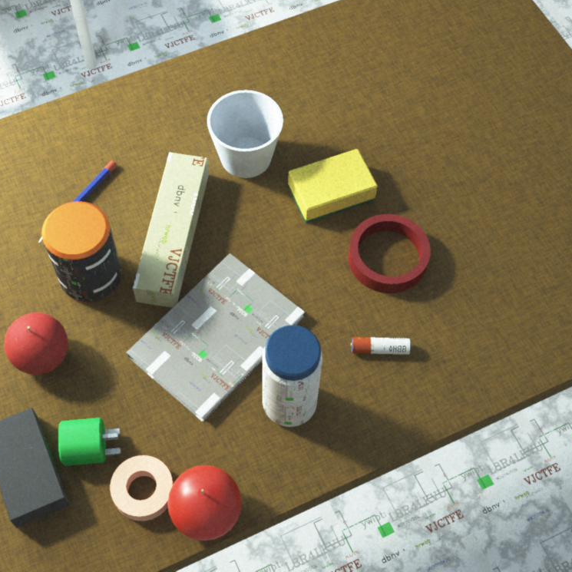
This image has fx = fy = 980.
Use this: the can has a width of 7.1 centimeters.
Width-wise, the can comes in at 7.1 centimeters.
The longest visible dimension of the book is 17.5 centimeters.
